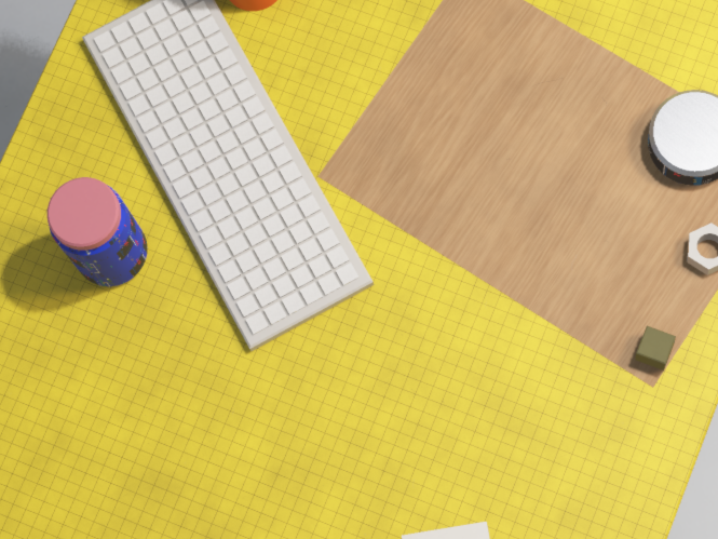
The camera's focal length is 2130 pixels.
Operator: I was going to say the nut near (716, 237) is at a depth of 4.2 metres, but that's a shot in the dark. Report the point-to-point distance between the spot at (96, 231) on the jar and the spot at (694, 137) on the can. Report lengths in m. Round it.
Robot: 0.6 metres.
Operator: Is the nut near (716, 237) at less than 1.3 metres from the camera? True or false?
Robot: False.
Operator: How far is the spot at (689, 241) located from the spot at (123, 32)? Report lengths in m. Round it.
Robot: 0.6 metres.
